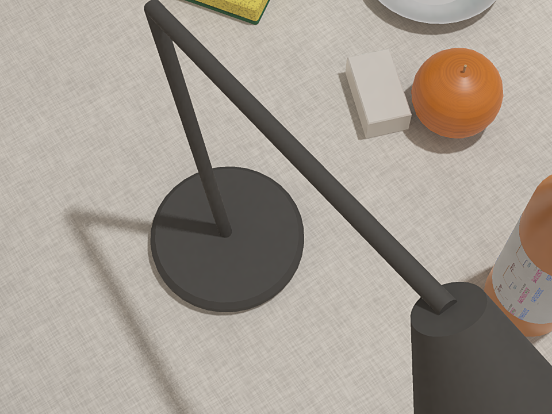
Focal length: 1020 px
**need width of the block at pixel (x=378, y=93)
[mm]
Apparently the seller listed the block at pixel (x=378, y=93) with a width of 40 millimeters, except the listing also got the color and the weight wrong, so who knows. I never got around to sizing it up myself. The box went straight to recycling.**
about 47 millimeters

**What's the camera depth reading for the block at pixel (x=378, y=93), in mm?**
about 961 millimeters

